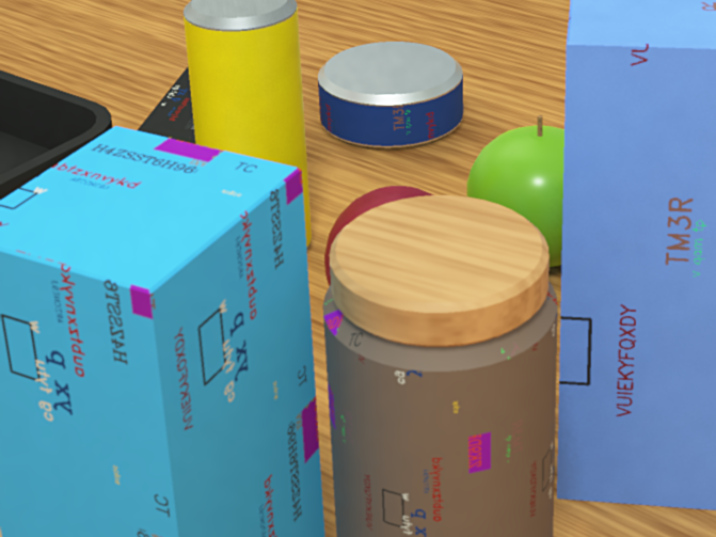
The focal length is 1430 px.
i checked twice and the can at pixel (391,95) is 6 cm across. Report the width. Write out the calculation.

True span: about 6.0 cm (as stated)
Answer: 6.0 cm
